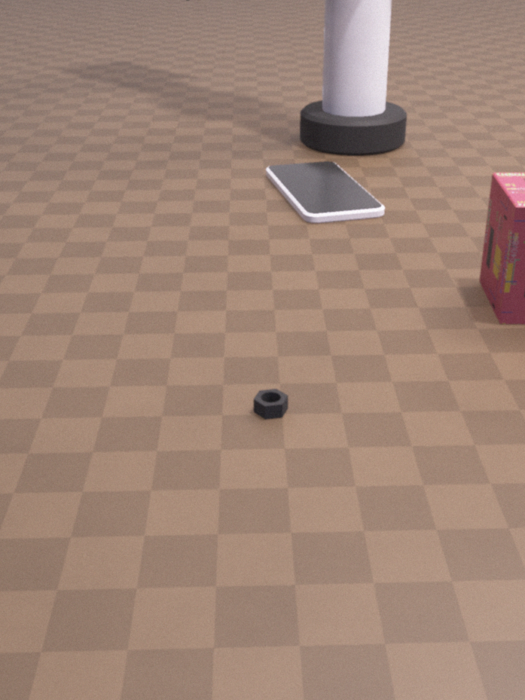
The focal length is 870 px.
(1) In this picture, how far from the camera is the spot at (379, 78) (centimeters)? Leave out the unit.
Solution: 87.5
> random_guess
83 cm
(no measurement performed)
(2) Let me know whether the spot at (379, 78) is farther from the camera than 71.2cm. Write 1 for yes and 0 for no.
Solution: 1
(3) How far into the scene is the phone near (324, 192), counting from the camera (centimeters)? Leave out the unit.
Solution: 75.5
